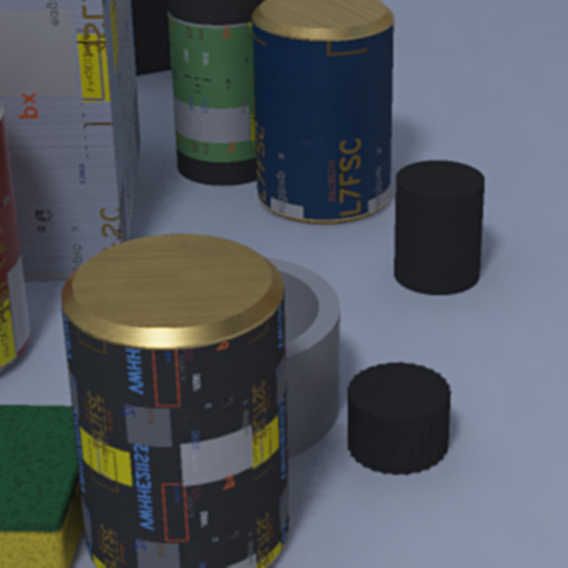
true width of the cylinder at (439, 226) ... 4.2 centimeters
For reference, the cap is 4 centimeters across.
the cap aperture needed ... 4 centimeters
